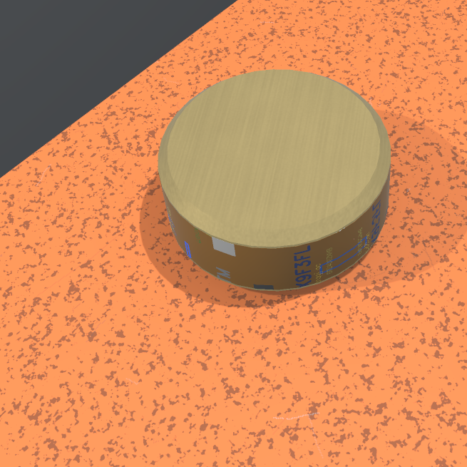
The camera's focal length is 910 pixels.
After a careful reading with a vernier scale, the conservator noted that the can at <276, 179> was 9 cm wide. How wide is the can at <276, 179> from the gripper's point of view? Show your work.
True span ≈ 9.0 cm (from the question)
There's nothing to calculate: the width is 9.0 cm.
